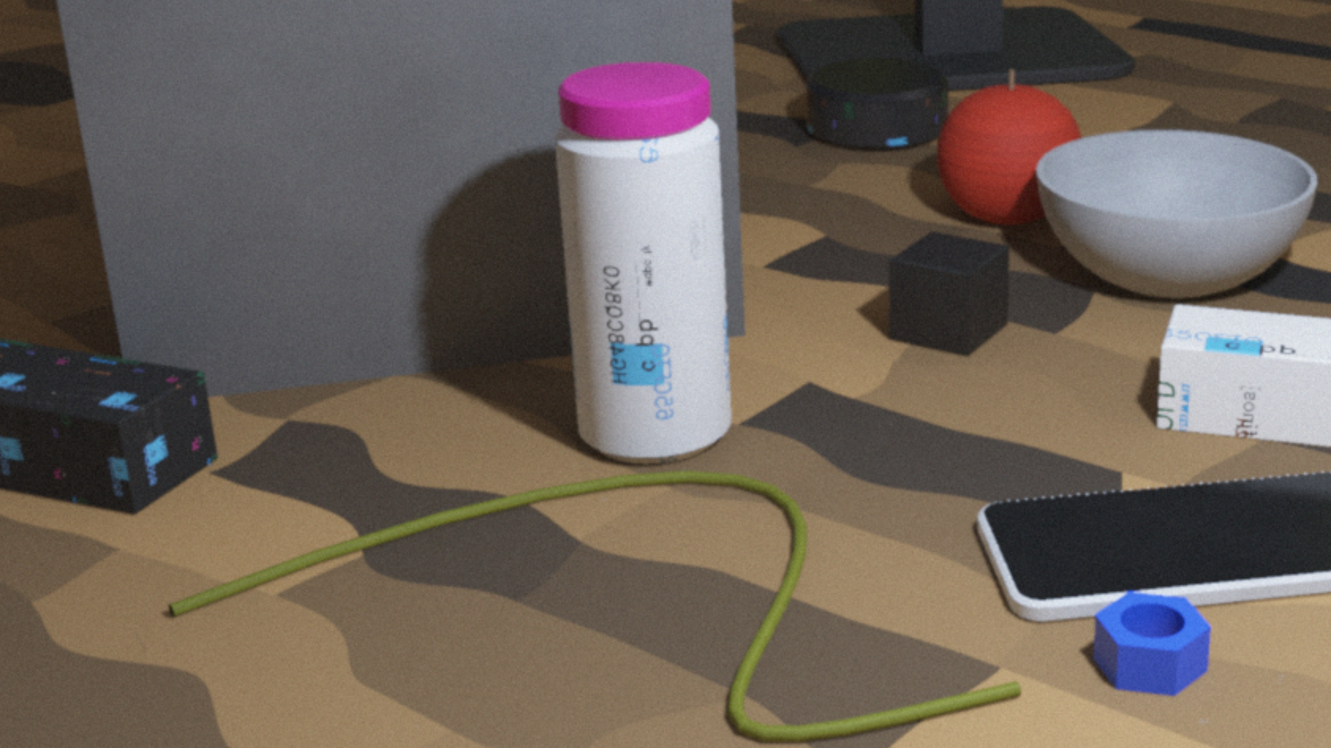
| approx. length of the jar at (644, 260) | 6.1 inches |
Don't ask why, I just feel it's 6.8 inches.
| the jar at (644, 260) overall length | 6.1 inches |
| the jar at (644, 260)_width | 2.3 inches |
